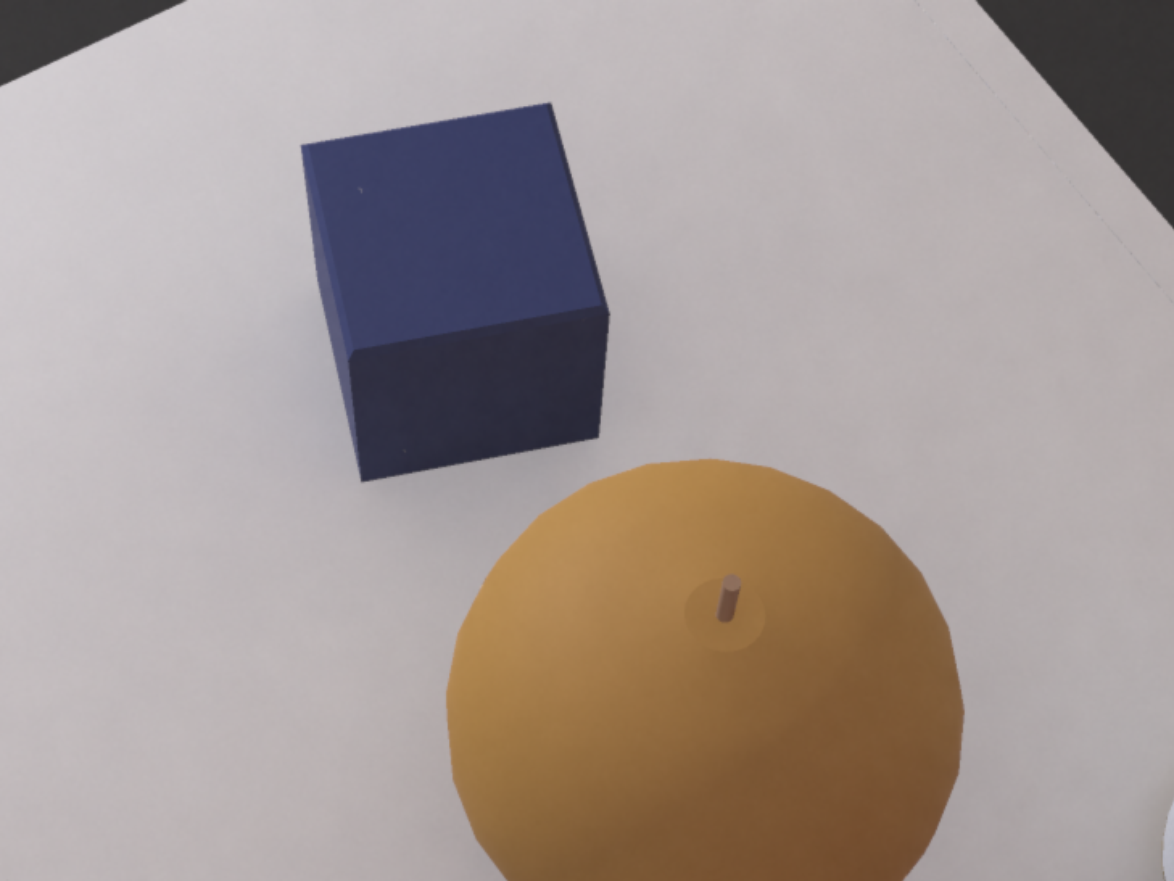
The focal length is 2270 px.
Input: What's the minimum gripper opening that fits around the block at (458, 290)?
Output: Approximately 4 centimeters.
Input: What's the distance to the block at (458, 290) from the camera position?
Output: It's about 37 centimeters away.
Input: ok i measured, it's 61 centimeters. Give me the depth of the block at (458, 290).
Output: That's given as 61 centimeters.
